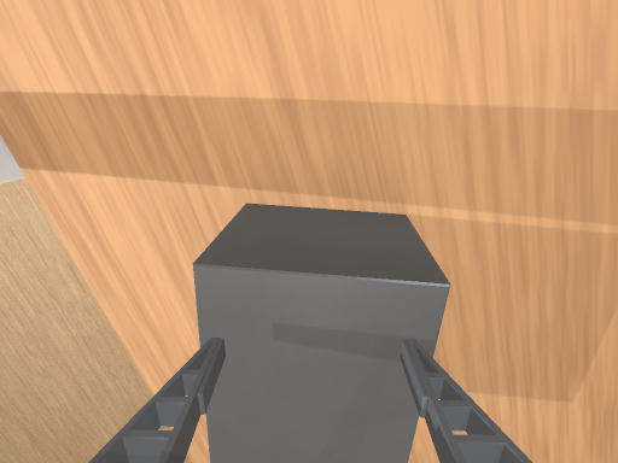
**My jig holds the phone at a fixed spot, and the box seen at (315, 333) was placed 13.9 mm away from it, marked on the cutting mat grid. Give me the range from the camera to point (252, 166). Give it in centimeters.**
approx. 20.4 cm

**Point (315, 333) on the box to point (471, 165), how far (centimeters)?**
approx. 13.5 cm

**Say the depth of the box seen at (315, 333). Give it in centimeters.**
It looks closer to 13.9 cm, so I'd double-check that 13.9 mm.

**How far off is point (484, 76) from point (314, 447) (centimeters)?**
approx. 21.2 cm

